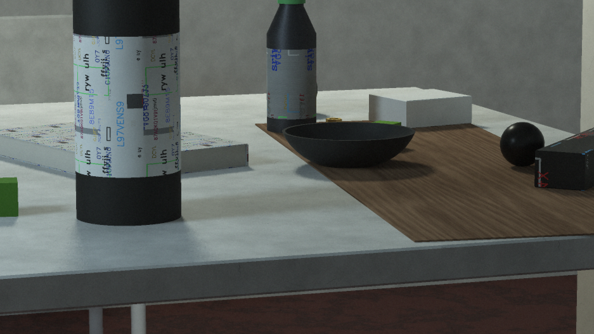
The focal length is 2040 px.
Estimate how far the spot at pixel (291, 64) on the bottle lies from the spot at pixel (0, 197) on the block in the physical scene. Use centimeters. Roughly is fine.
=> Roughly 54 centimeters
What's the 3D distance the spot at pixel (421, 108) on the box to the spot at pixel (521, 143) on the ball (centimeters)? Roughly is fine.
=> Roughly 30 centimeters
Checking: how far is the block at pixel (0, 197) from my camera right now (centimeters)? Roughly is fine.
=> Roughly 171 centimeters
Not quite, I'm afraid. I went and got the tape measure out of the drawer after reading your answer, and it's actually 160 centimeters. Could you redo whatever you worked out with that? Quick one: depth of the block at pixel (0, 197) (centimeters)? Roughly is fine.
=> 160 centimeters
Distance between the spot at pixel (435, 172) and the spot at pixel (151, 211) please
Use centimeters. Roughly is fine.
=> Roughly 33 centimeters
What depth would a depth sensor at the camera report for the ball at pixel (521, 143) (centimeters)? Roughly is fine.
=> Roughly 182 centimeters
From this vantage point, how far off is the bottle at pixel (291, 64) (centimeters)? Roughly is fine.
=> Roughly 204 centimeters
